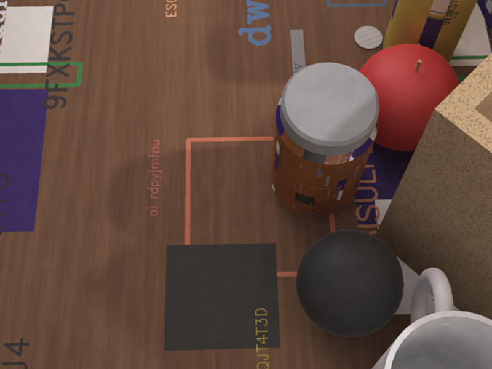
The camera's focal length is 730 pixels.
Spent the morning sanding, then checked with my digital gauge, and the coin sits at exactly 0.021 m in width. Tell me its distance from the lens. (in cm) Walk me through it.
True size = 2.1 cm (from the question)
Edge pixels: (354, 38), (382, 38)
Size in pixels = 382 - 354 = 28 px
Depth = focal length * true size / size in pixels = 730 * 2.1 / 28 = 54.8 cm
